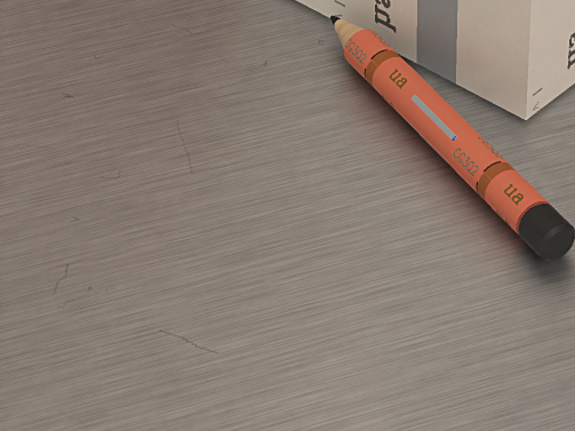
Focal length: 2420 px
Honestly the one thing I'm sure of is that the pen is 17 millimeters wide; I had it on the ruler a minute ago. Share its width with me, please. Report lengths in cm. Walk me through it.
Real span = 1.7 cm (as stated)
So the width is 1.7 cm.
